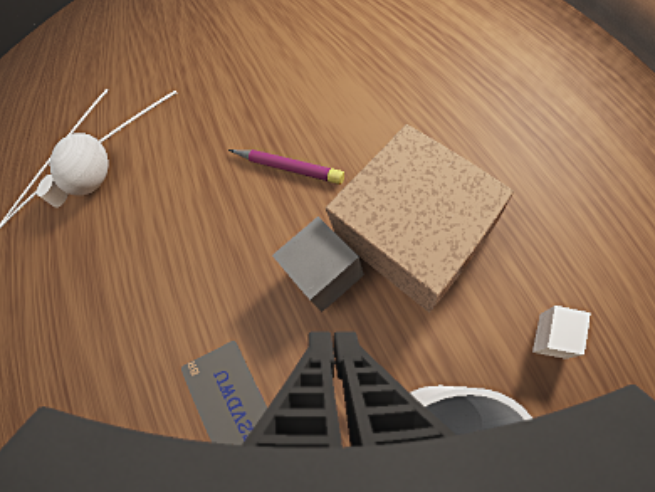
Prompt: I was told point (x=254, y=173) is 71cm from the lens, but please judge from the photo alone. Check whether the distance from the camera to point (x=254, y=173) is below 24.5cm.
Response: no

